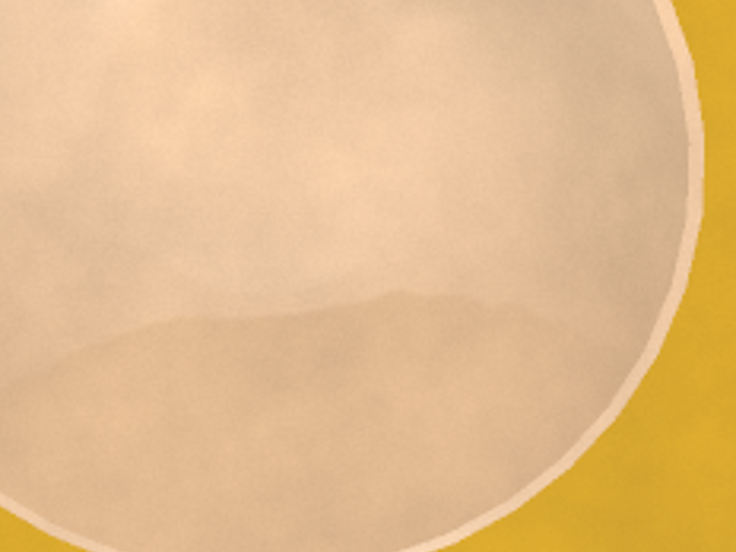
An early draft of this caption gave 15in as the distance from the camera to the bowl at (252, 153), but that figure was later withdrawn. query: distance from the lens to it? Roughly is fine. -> 12in
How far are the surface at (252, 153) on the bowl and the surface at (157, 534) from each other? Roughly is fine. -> 4in
